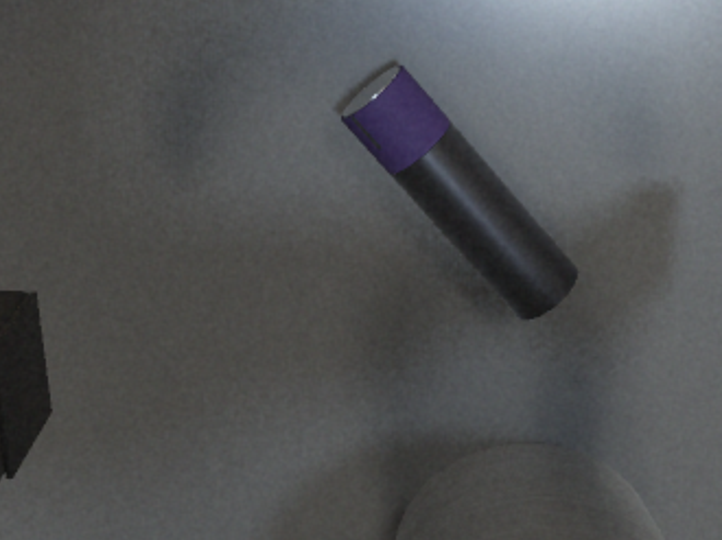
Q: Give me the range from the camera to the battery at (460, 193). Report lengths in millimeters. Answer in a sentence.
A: In camera coordinates, the battery at (460, 193) has a depth of 177 millimeters.
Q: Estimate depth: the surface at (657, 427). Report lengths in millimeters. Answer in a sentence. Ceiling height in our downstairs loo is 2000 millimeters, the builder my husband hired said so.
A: The distance from the camera to the surface at (657, 427) is 211 millimeters.
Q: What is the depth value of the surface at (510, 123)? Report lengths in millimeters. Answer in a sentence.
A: The range from the camera to the surface at (510, 123) is 186 millimeters.
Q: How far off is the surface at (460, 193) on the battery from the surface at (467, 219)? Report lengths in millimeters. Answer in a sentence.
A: As the crow flies, the surface at (460, 193) on the battery to the surface at (467, 219) is 5 millimeters.
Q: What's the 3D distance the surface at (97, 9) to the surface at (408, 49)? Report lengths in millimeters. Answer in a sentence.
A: The Euclidean distance from the surface at (97, 9) to the surface at (408, 49) measures 55 millimeters.
